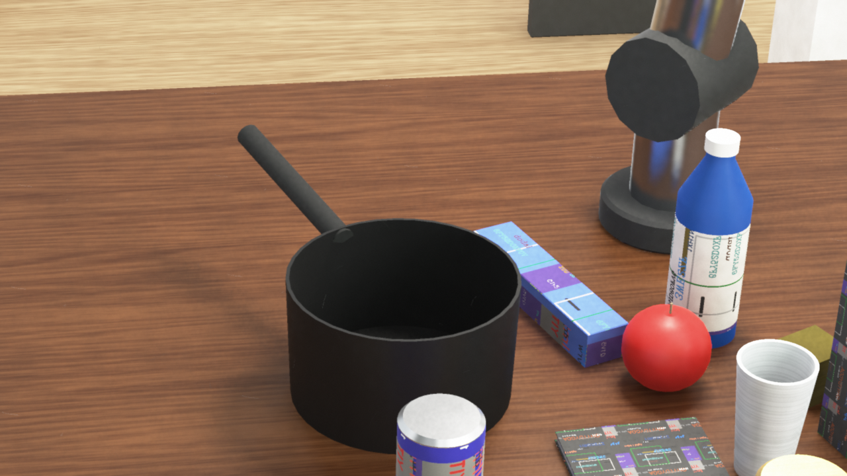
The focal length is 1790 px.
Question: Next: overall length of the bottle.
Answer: 0.18m

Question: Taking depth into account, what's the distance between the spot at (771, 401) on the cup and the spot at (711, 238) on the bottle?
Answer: 0.21m

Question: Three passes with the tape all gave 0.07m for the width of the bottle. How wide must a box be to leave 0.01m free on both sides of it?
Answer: 0.09m

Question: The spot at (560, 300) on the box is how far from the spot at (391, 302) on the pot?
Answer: 0.16m

